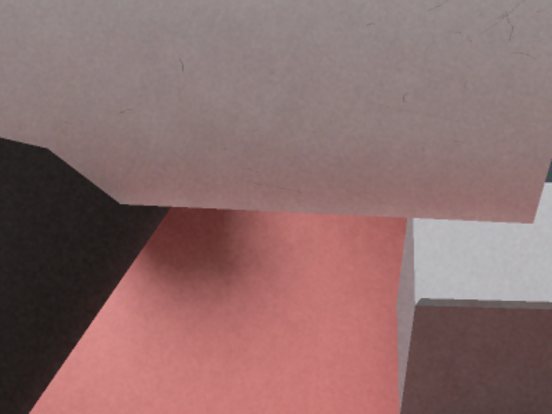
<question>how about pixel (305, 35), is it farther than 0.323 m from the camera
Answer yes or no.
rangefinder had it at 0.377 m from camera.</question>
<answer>Yes.</answer>
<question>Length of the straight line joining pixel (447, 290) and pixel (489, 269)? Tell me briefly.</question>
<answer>0.014 m</answer>
